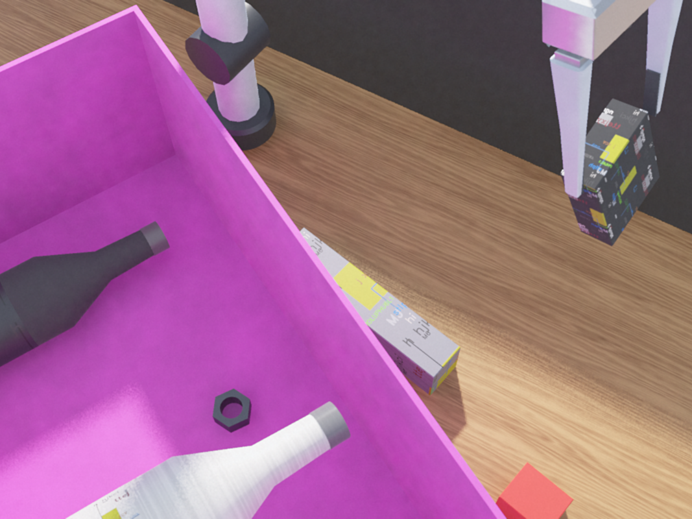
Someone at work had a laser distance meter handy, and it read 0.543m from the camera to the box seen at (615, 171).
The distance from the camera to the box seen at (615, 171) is 0.543m.
